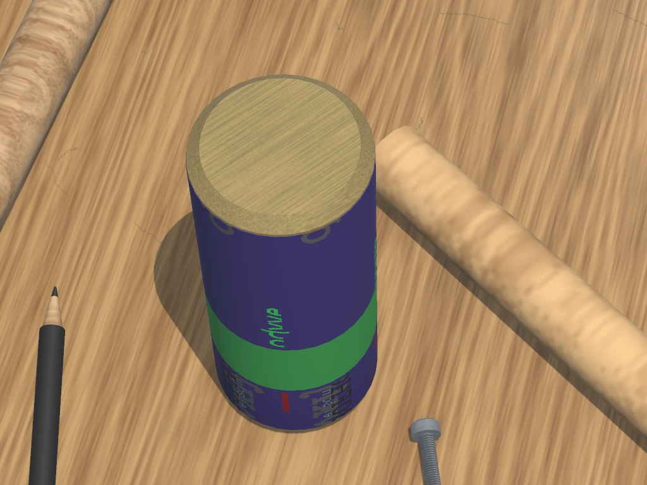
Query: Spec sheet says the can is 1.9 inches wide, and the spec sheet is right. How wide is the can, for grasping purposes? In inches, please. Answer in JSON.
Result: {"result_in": 1.9}
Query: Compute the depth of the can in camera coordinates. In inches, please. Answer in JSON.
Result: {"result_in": 22.5}
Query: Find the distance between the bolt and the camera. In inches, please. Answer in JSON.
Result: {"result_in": 26.1}
